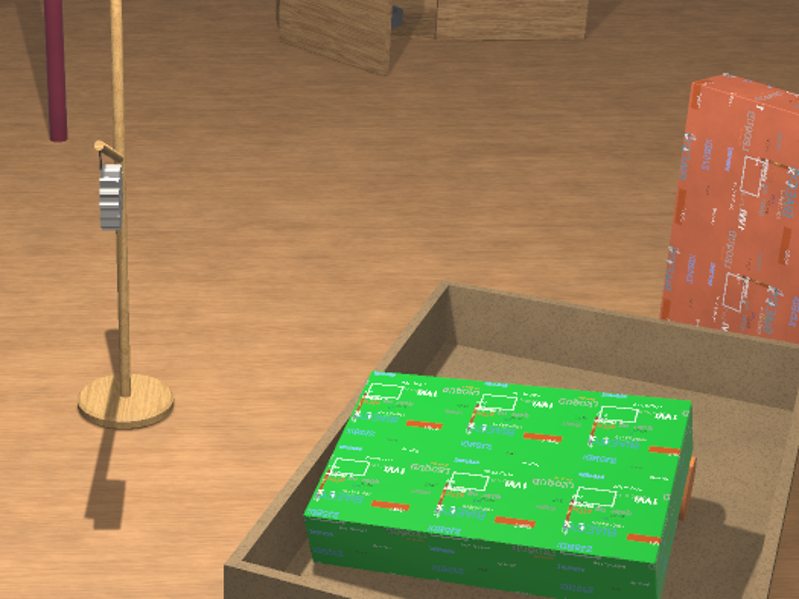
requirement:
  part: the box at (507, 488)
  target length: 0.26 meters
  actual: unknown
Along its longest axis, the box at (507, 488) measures 0.3 meters.
